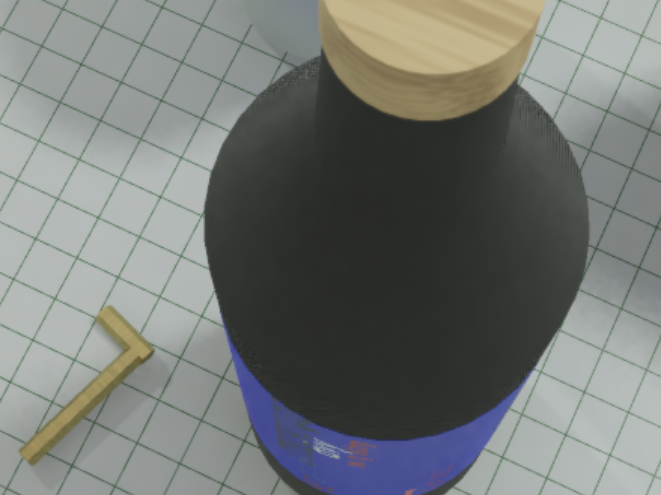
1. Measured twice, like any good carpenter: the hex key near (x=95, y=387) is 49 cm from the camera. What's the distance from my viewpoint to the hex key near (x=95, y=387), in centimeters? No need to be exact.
49 cm.
